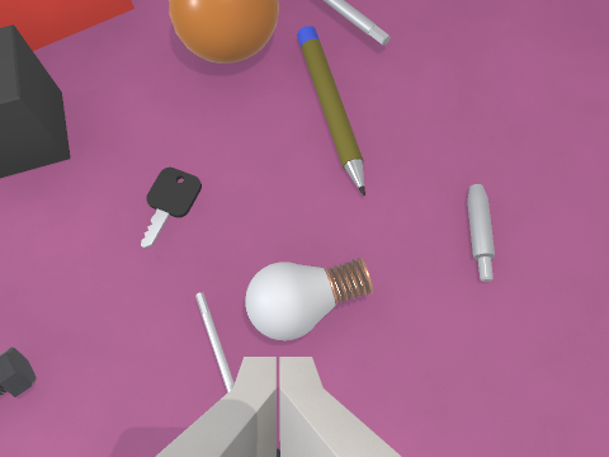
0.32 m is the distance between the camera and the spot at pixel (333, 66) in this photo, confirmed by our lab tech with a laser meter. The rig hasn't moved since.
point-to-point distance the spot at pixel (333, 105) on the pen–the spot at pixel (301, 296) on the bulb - 0.11 m
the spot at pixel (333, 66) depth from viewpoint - 0.32 m
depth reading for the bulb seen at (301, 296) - 0.24 m
